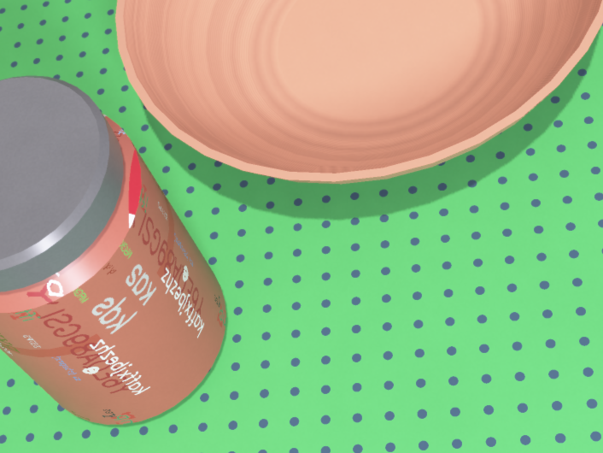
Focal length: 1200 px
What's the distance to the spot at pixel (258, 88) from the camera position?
456 mm
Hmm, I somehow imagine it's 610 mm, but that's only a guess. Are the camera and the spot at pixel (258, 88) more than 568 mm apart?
no
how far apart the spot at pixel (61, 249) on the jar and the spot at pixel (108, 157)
28 mm
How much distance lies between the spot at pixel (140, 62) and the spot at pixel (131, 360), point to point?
119 mm
